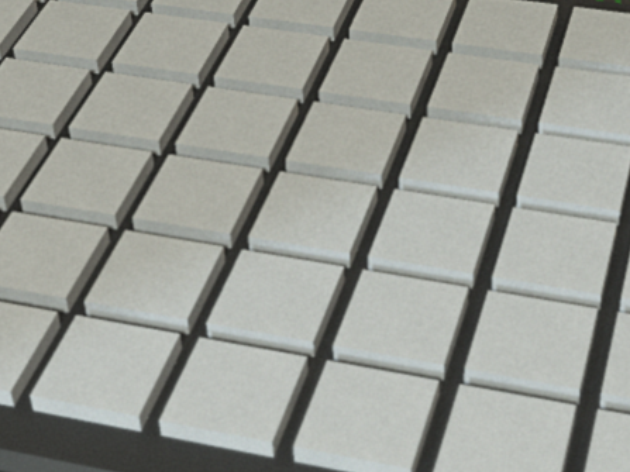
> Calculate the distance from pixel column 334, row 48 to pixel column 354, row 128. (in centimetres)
2.8 centimetres.
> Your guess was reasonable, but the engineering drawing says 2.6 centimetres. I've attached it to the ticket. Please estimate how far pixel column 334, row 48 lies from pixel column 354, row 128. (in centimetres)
2.6 centimetres.
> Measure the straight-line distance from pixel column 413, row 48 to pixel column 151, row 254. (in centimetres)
6.2 centimetres.
